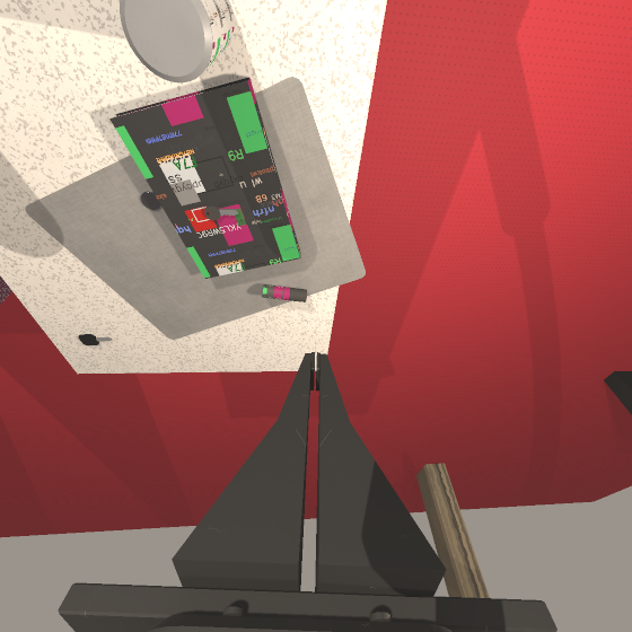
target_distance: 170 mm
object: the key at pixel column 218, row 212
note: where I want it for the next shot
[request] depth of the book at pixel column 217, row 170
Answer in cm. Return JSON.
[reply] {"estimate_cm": 36.6}
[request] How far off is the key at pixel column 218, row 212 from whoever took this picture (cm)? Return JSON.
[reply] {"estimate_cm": 39.8}
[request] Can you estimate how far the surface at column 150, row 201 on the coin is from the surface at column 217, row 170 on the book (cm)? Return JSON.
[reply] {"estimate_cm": 10.3}
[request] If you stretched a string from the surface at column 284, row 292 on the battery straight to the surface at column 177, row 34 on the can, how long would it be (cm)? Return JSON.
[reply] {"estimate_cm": 33.8}
